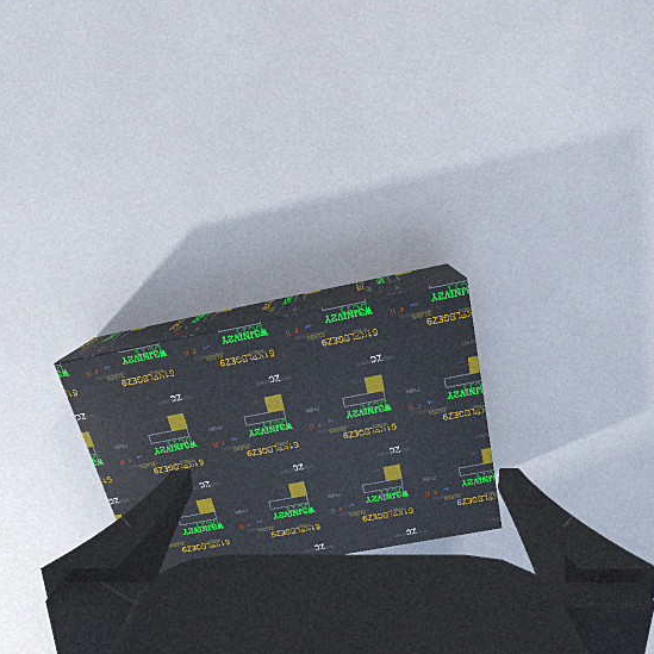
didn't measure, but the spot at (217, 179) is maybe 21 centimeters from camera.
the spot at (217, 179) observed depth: 25.8 centimeters
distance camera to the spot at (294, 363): 23.9 centimeters
